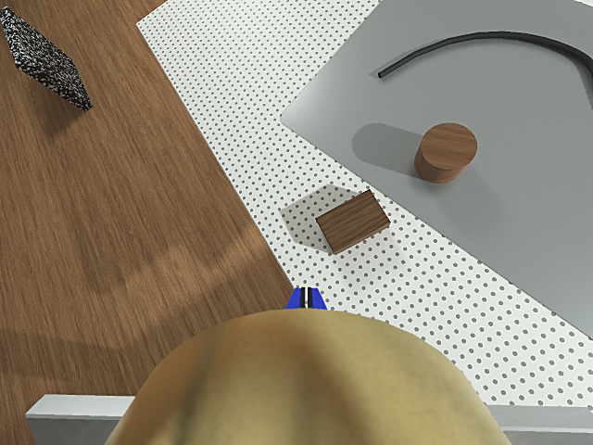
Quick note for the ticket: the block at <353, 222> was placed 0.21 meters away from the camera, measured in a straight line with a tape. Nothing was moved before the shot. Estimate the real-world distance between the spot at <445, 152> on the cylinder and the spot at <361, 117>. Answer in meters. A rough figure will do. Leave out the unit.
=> 0.08
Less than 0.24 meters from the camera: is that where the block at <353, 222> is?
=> Yep
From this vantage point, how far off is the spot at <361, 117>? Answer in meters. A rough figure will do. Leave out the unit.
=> 0.25
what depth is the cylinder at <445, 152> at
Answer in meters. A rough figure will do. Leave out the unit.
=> 0.2
